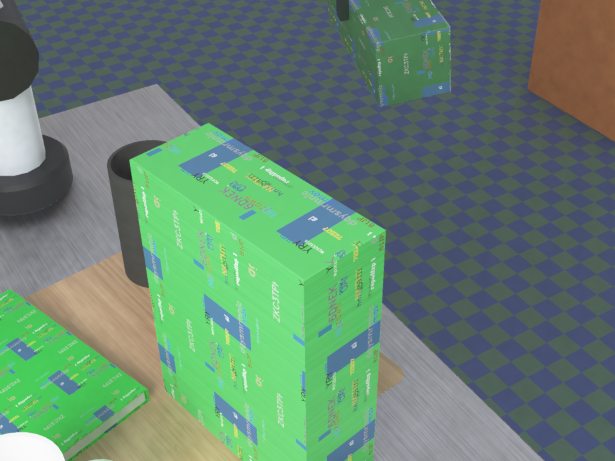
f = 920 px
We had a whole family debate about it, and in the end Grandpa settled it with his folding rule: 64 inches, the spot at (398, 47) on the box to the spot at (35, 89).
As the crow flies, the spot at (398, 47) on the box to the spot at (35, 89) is 64 inches.
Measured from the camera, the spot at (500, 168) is 73 inches away.
